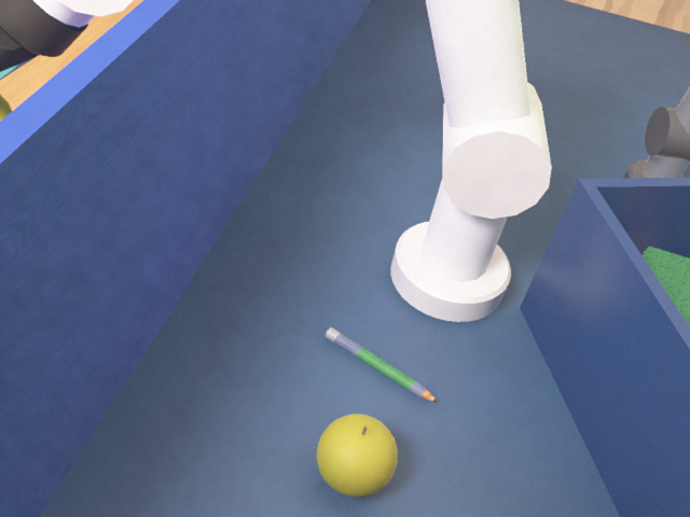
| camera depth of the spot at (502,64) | 602 millimeters. |
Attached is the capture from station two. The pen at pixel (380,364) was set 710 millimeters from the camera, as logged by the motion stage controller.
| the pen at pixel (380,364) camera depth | 710 millimeters. |
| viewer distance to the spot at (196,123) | 643 millimeters. |
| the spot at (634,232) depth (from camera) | 737 millimeters. |
